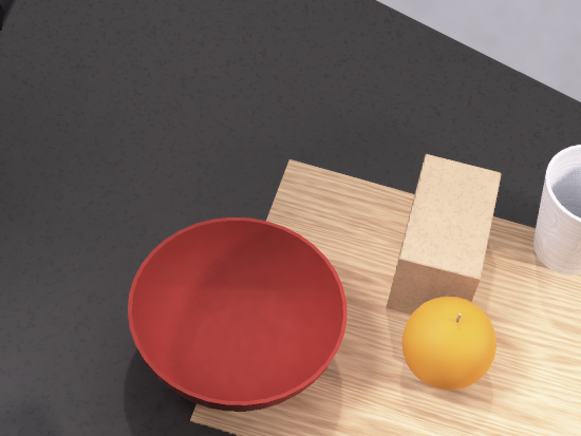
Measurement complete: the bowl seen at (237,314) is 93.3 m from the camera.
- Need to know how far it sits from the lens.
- About 93.3 centimeters, going by the photo. Is 93.3 m a typo?
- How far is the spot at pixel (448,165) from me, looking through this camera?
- 94.5 centimeters
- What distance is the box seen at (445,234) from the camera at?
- 90.5 centimeters
